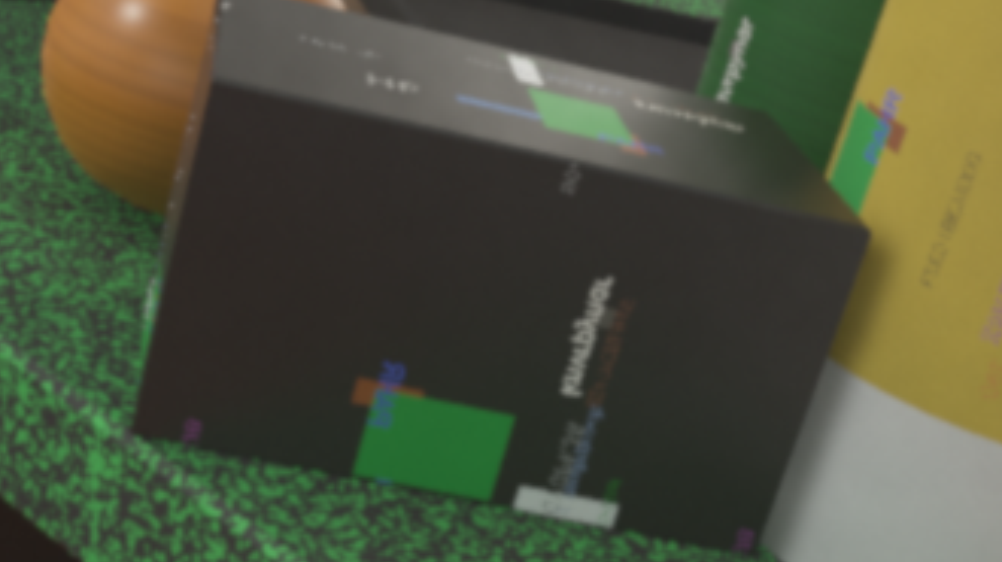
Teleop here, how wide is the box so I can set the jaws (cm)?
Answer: 12 centimetres
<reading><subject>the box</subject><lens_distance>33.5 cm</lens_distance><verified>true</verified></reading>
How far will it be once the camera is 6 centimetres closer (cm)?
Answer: 27.5 centimetres
